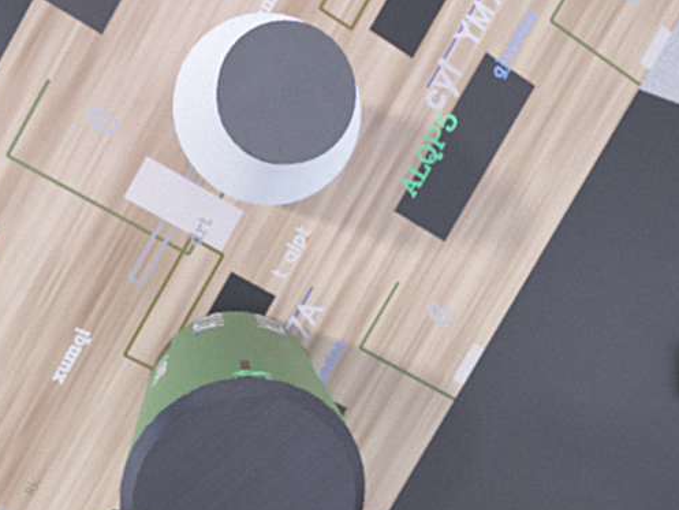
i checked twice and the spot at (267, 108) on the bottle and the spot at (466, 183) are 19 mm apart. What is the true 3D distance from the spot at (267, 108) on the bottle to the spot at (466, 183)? That 19 mm doesn't fit this picture. I'd estimate 18.6 cm.
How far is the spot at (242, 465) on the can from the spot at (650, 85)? 99.4 cm
